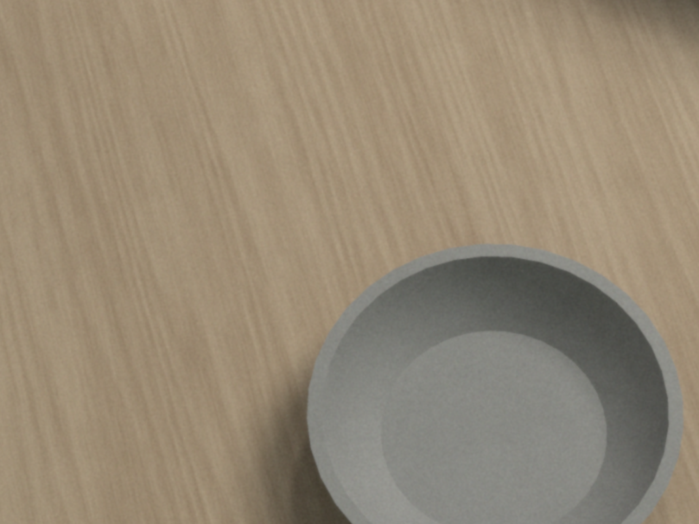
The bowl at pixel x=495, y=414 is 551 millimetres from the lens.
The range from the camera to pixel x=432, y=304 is 560 millimetres.
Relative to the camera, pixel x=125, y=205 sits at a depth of 588 millimetres.
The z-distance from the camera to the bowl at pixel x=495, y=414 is 551 millimetres.
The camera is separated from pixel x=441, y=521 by 538 millimetres.
